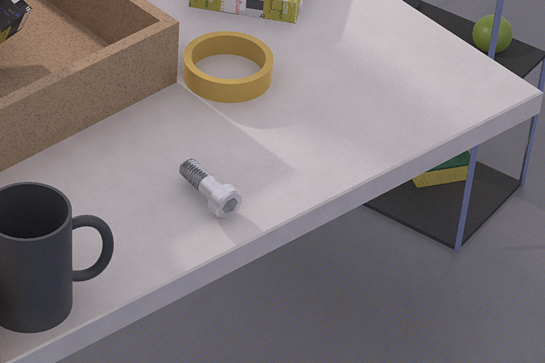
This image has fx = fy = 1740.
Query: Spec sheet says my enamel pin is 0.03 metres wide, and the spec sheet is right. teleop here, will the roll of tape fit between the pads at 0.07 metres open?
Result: No.
